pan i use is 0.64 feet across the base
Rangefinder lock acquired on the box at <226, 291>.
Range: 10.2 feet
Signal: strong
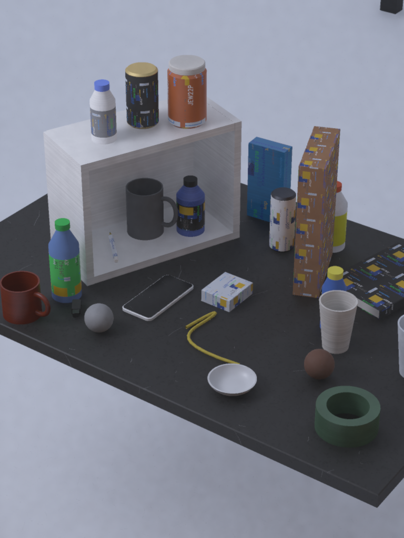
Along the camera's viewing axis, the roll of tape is 8.7 feet out.
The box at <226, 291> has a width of 0.3 feet.
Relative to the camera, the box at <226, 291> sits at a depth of 10.2 feet.
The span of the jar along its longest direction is 0.6 feet.
